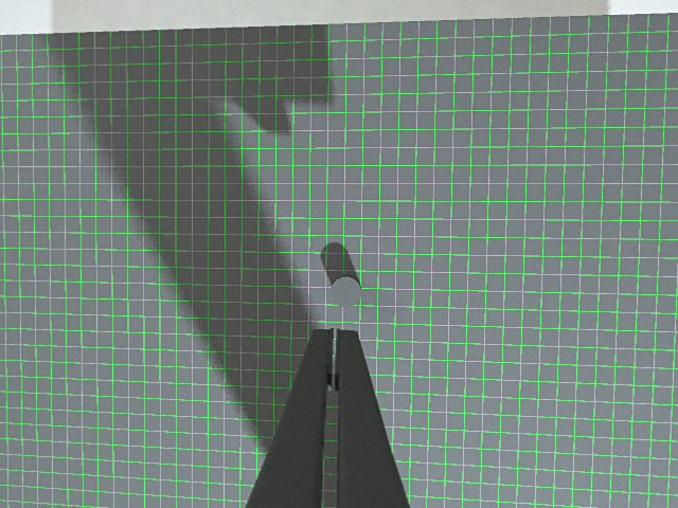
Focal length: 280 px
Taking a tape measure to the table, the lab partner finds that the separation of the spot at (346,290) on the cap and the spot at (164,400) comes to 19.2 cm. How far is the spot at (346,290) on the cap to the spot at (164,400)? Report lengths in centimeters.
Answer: 19.2 cm
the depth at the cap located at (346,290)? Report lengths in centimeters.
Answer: about 20.9 cm
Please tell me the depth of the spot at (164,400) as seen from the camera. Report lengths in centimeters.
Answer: about 24.7 cm
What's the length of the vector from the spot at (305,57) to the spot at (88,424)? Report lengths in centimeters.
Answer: about 37.2 cm
